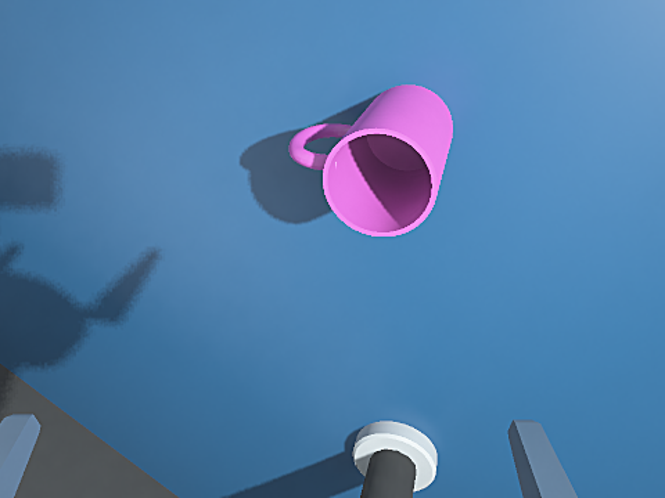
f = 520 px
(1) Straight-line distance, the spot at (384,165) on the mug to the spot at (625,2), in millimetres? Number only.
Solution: 184
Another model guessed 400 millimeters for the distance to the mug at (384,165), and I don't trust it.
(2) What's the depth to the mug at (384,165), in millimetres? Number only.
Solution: 408
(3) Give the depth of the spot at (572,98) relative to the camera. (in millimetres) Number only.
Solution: 355
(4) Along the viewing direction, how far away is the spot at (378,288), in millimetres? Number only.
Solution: 474
